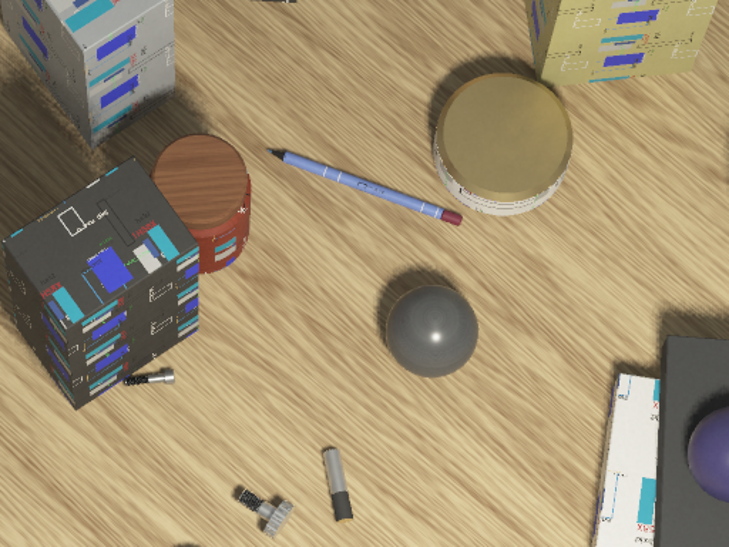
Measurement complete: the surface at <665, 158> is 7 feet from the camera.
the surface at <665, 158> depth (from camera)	7 feet
